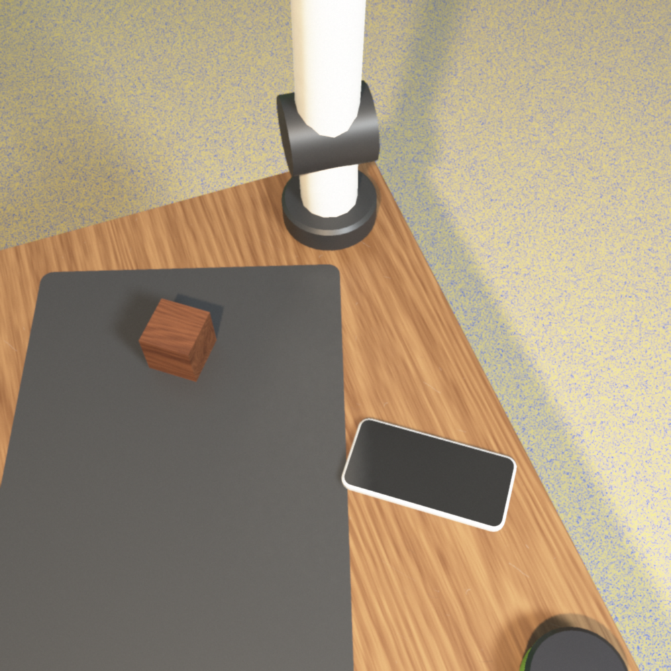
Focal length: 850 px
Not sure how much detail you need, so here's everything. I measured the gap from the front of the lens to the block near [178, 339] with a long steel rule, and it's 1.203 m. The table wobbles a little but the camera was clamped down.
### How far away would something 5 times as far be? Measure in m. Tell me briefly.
It works out to 6.015 m.

